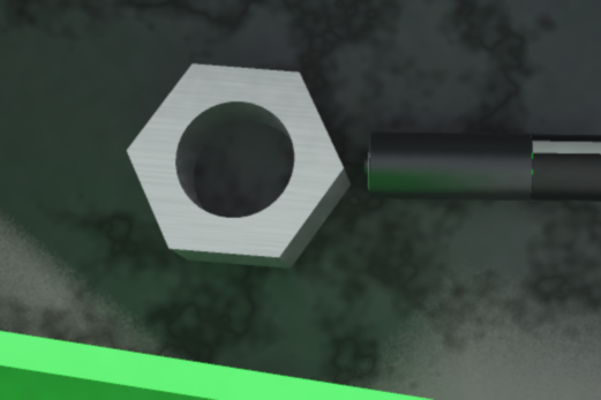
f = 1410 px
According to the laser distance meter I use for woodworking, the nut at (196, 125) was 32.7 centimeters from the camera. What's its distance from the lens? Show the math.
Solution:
Distance from the camera ~ 32.7 cm (as stated)
There's nothing to calculate: the depth is 32.7 cm.
